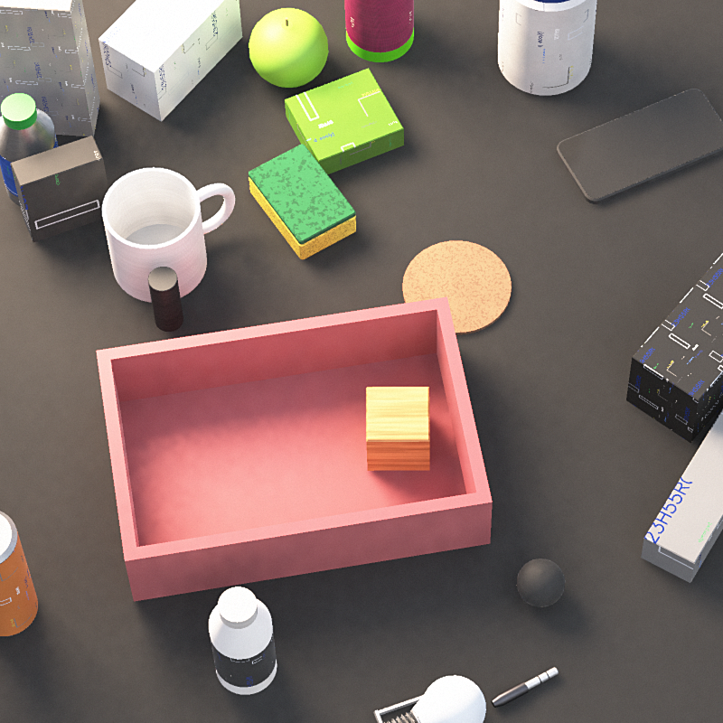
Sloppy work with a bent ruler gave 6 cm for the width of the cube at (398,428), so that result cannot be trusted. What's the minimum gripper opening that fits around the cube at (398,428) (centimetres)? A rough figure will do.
5
